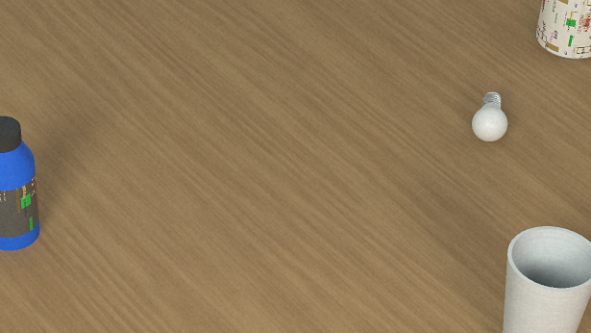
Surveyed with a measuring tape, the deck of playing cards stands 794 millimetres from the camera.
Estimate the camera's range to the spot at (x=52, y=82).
Somewhere near 1492 millimetres.
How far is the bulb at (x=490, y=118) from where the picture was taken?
It's 1435 millimetres away.
